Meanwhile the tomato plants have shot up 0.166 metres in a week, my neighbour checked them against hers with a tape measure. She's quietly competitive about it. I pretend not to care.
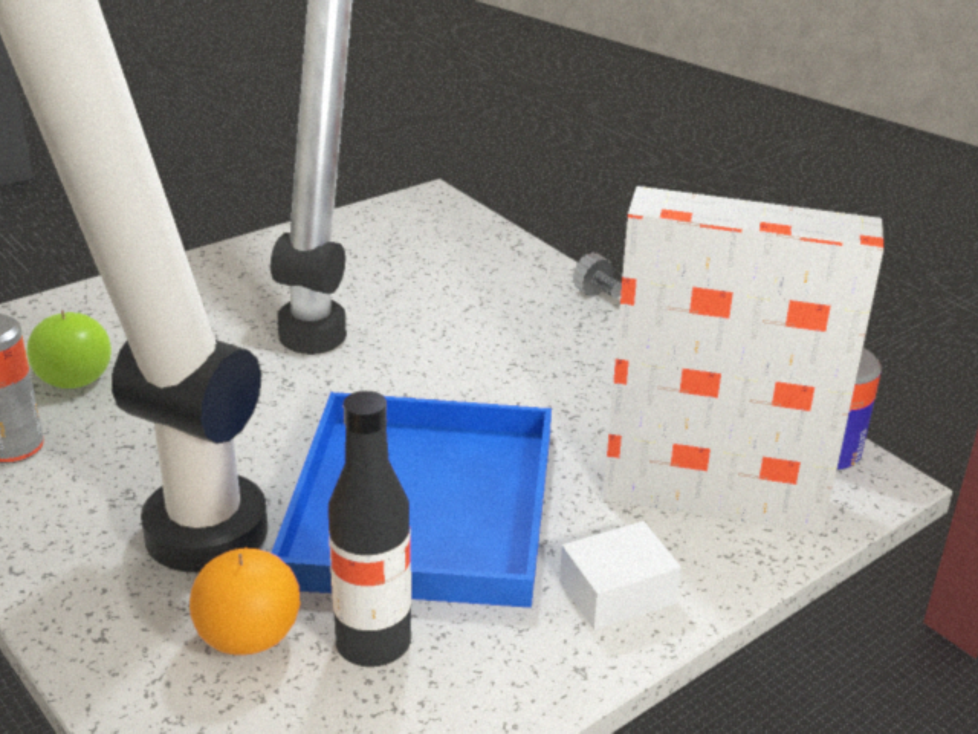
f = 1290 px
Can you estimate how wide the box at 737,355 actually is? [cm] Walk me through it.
Depth: about 109.6 cm
Endpoints: (617, 345), (855, 376)
Size in the image = sqrt((855 - 617)^2 + (376 - 345)^2) = 240 px
True size = depth * size in the image / focal length = 109.6 * 240 / 1290 = 20.4 cm
